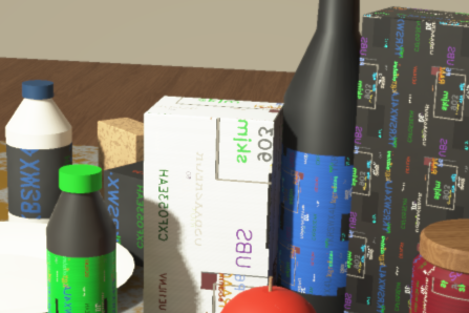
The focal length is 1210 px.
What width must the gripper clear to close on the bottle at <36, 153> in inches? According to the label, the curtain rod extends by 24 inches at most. About 2.4 inches
